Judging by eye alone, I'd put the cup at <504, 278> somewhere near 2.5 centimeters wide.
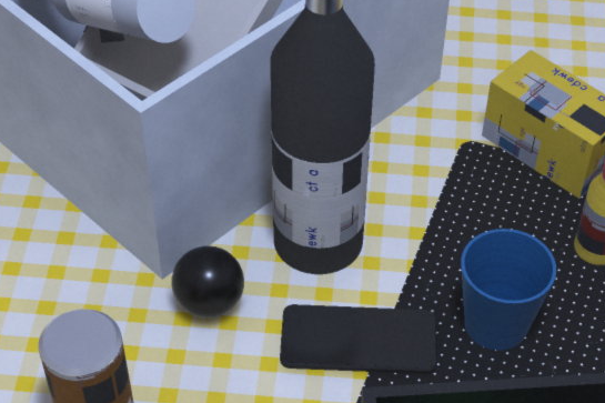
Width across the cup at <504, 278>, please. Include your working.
Depth ≈ 114.5 cm
Edges: (462, 267), (540, 308)
Size in the image = √((540 - 462)² + (308 - 267)²) = 88 px
Focal length ≈ 1280 px
Real size = depth · size in the image / focal length = 114.5 · 88 / 1280 = 7.9 cm
